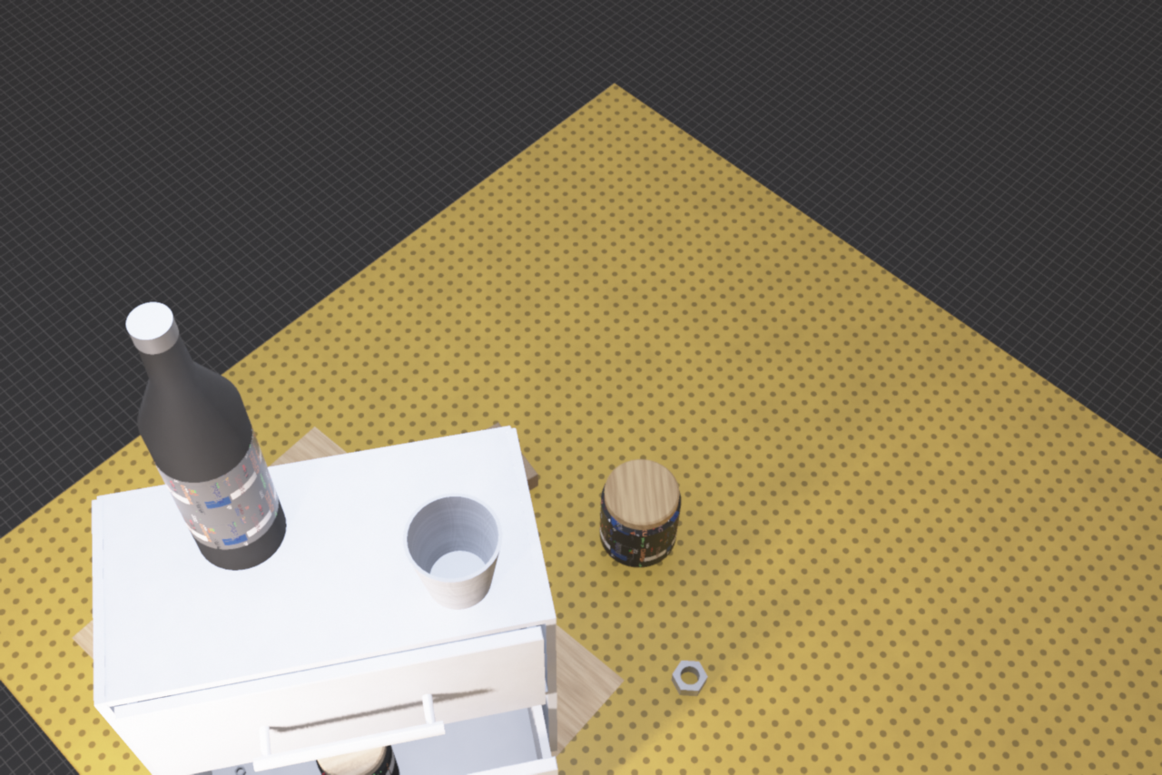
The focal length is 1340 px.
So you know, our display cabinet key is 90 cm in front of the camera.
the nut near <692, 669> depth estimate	142 cm
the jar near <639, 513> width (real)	8 cm
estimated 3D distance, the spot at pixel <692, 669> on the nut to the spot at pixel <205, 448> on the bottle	65 cm
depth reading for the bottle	96 cm
